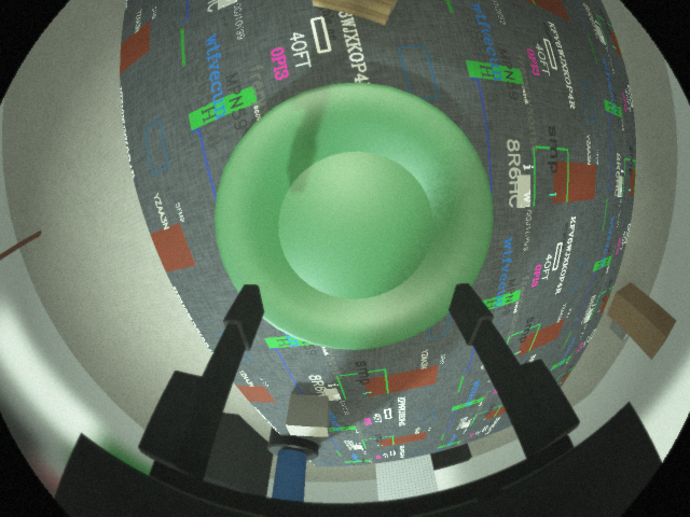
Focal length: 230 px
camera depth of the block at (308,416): 21.4 cm
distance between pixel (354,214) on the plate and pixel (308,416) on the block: 21.5 cm
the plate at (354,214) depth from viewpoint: 15 cm
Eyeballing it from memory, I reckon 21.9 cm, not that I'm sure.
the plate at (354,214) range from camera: 15 cm
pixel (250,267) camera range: 15.4 cm
